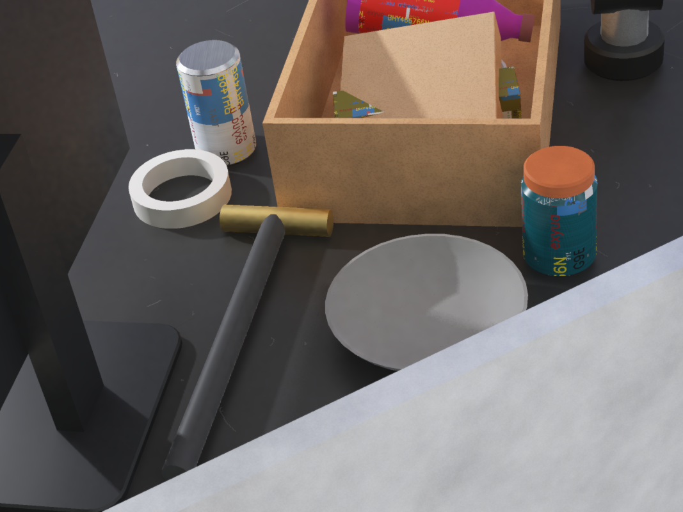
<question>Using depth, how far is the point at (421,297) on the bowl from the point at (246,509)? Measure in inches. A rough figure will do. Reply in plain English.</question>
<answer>The Euclidean distance from the point at (421,297) on the bowl to the point at (246,509) measures 23in.</answer>
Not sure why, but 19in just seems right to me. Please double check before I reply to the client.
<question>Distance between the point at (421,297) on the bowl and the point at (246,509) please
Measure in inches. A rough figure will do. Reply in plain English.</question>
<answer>The direct distance between the point at (421,297) on the bowl and the point at (246,509) works out to 23in.</answer>
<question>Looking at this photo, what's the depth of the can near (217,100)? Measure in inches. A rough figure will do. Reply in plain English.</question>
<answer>Along the camera's viewing axis, the can near (217,100) is 52in out.</answer>
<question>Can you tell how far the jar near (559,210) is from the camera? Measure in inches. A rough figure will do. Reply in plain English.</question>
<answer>The camera sees the jar near (559,210) at a depth of 45in.</answer>
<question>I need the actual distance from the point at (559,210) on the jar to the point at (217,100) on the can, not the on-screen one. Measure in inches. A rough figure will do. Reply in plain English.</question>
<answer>Straight-line distance, the point at (559,210) on the jar to the point at (217,100) on the can: 15in.</answer>
